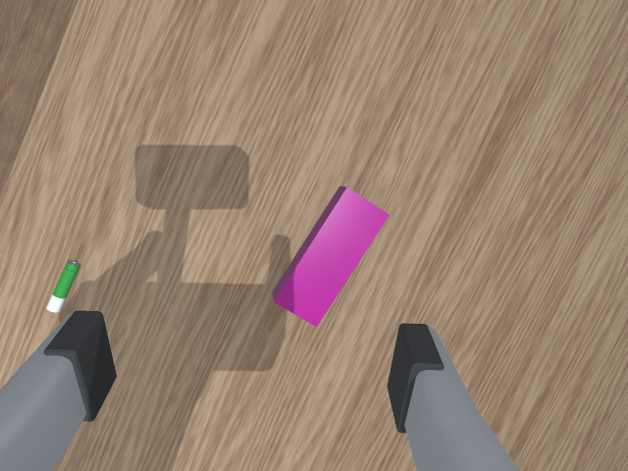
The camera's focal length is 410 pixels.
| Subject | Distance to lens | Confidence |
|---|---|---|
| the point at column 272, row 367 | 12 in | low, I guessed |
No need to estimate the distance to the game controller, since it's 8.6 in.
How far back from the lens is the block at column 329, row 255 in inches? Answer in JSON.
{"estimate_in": 13.4}
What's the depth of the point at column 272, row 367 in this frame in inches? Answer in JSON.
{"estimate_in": 14.9}
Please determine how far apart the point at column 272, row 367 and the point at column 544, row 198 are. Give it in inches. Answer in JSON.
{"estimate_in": 11.6}
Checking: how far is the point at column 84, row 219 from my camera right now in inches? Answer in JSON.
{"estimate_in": 13.2}
